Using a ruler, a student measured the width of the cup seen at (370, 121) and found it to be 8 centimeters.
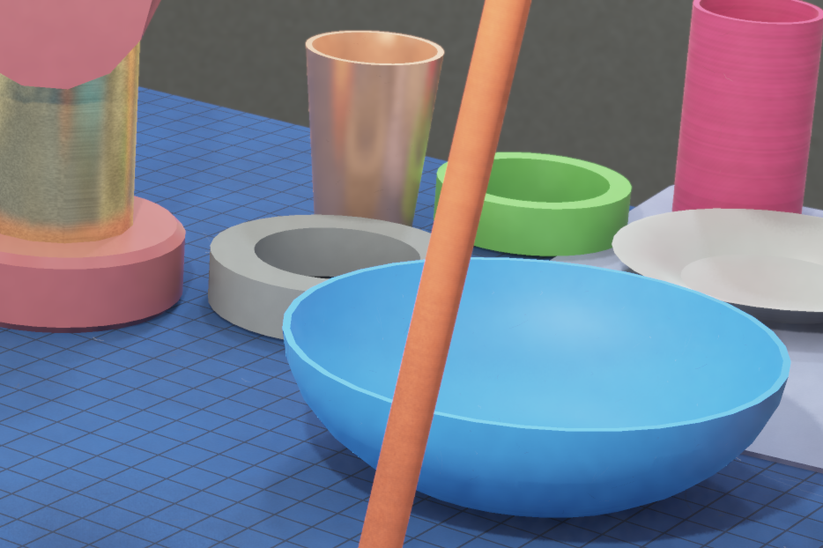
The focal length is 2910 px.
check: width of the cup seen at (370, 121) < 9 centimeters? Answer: yes
